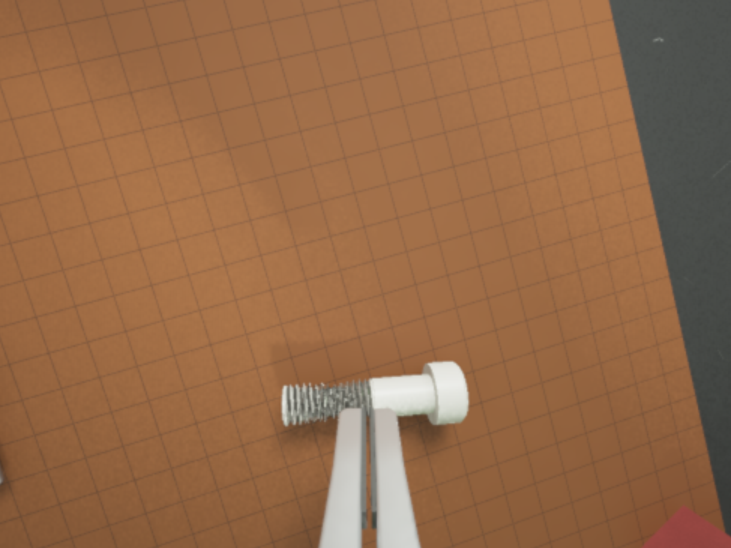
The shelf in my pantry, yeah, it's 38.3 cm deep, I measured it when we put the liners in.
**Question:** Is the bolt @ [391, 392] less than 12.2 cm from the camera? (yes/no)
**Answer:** No.

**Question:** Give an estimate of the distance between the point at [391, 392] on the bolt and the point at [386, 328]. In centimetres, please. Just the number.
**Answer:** 2.9

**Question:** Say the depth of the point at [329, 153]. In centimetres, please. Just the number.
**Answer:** 16.4

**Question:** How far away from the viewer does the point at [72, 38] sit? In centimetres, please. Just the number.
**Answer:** 15.2

